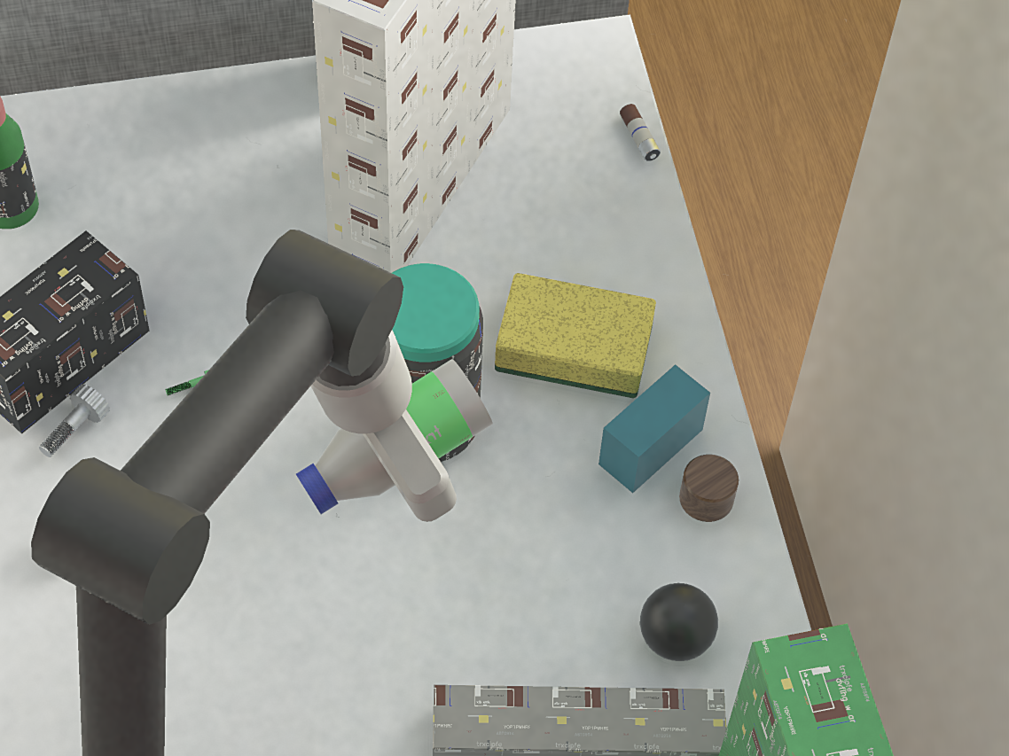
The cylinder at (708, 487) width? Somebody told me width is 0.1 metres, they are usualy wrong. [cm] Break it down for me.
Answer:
Depth ~ 151.7 cm
Edges: (682, 481), (735, 494)
Size in the image = sqrt((735 - 682)**2 + (494 - 481)**2) = 55 px
Focal length ~ 2150 px
True size = depth * size in the image / focal length = 151.7 * 55 / 2150 = 3.9 cm
